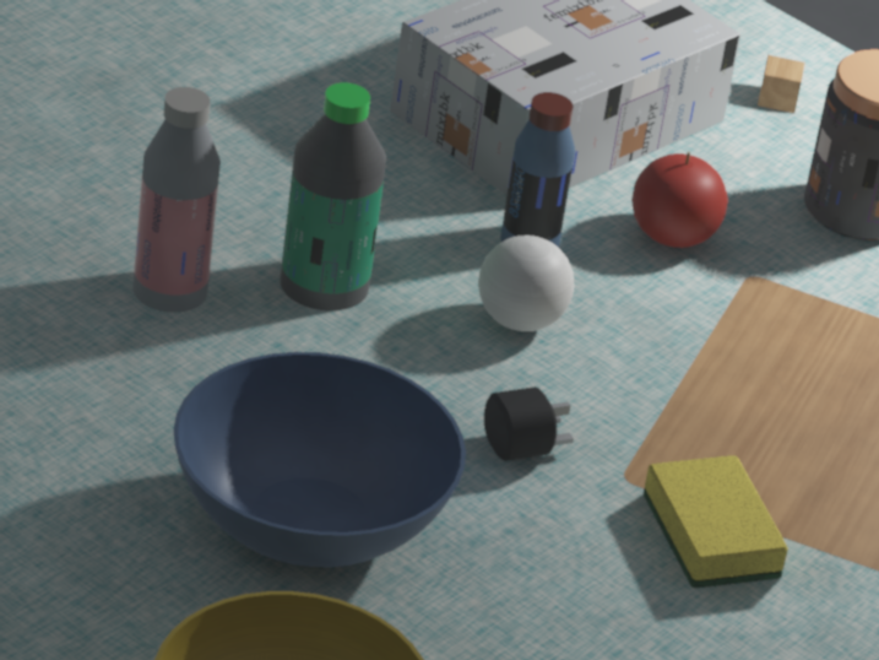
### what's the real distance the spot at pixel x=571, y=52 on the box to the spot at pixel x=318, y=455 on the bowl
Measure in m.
0.45

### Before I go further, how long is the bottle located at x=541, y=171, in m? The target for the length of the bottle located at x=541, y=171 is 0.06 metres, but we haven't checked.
0.11

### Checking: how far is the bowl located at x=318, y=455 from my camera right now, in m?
2.44

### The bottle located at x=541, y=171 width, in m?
0.04

